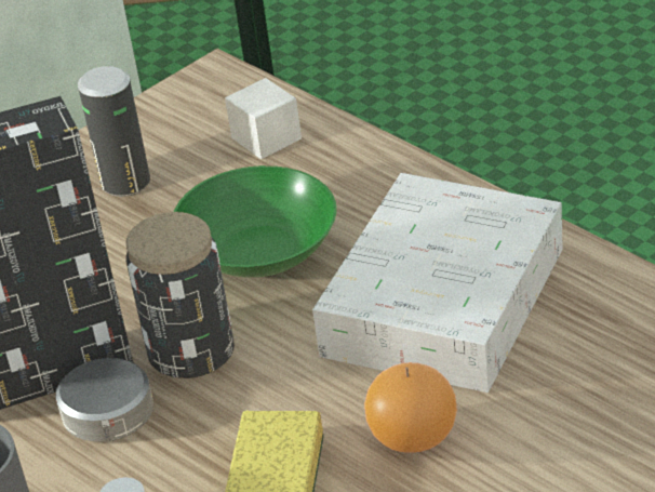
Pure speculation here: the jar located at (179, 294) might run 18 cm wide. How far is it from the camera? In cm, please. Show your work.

Real span ≈ 8.2 cm
Endpoints: (135, 304), (223, 286)
Span in the image = sqrt((223 - 135)^2 + (304 - 286)^2) = 90 px
Focal length ≈ 1900 px
Depth = focal length * real span / span in the image = 1900 * 8.2 / 90 = 173.1 cm
